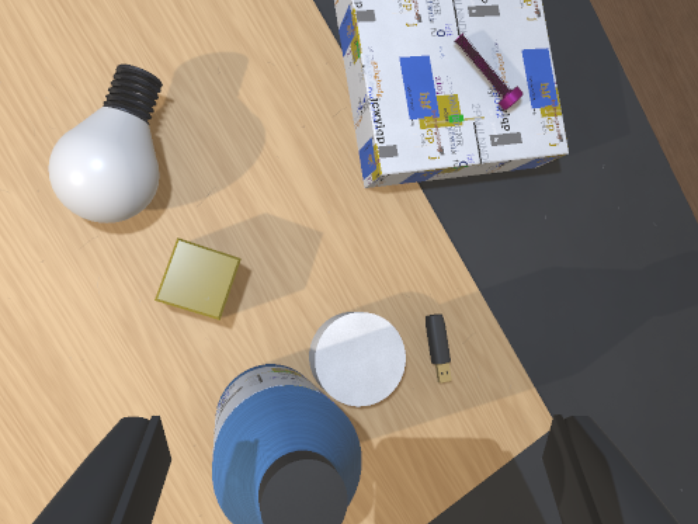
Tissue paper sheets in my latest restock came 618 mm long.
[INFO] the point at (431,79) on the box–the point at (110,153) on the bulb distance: 187 mm
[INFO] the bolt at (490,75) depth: 348 mm
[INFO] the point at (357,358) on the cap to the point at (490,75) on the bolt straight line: 188 mm
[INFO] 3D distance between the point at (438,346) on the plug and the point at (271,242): 124 mm
